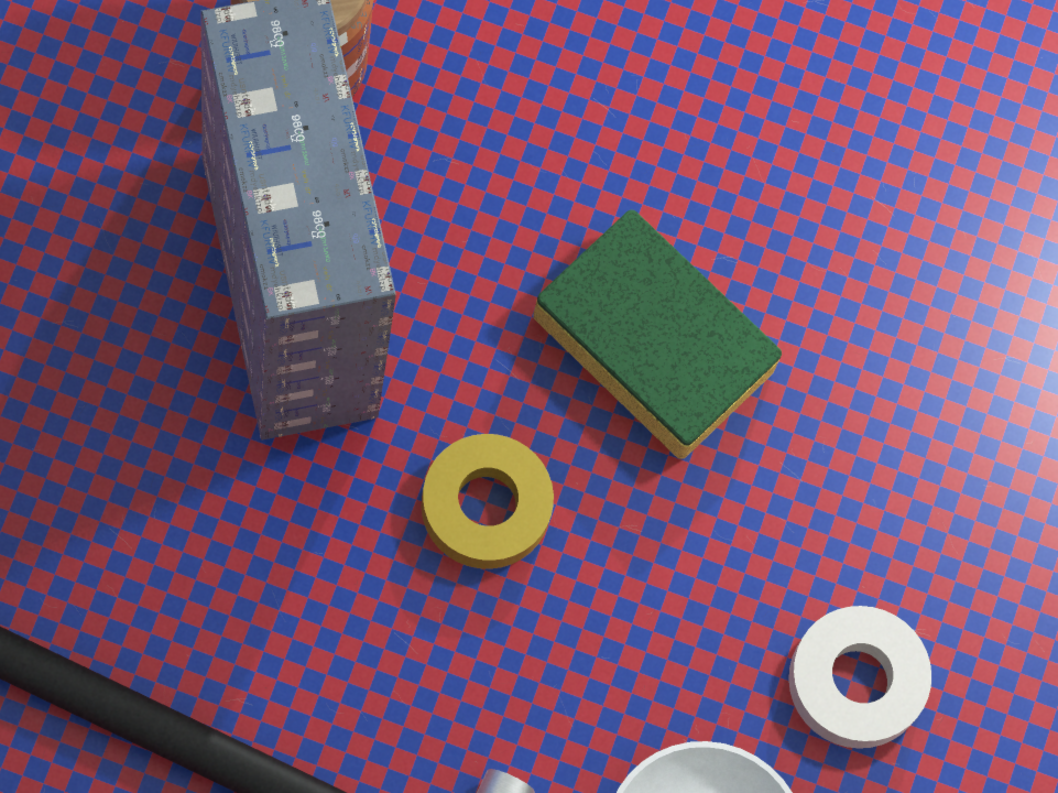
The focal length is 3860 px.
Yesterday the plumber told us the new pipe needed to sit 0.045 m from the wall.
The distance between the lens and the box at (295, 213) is 1.87 m.
